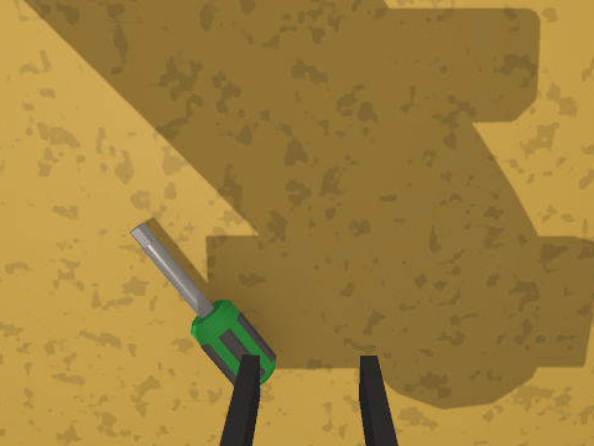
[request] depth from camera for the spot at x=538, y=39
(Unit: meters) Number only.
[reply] 0.25
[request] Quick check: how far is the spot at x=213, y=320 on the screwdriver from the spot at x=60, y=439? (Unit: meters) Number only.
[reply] 0.13
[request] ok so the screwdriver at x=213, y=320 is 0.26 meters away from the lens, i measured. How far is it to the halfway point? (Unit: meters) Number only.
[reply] 0.13
